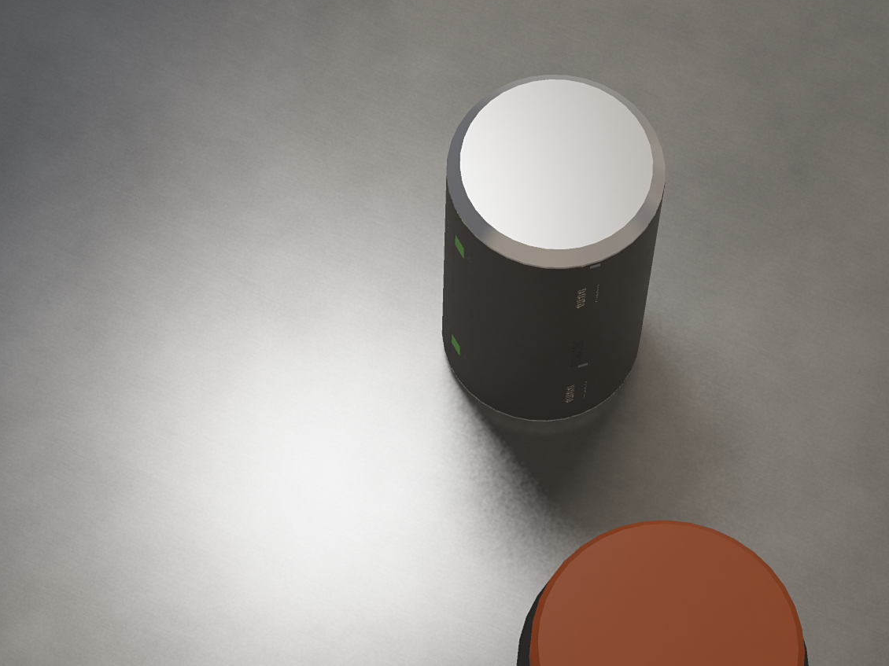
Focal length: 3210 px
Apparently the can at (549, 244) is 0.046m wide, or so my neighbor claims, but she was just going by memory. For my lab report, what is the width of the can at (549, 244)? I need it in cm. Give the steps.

Depth ≈ 98.5 cm
Edges: (445, 244), (654, 251)
Apparent span = √((654 − 445)² + (251 − 244)²) = 209 px
Actual span = depth × apparent span ÷ focal length = 98.5 × 209 ÷ 3210 = 6.4 cm
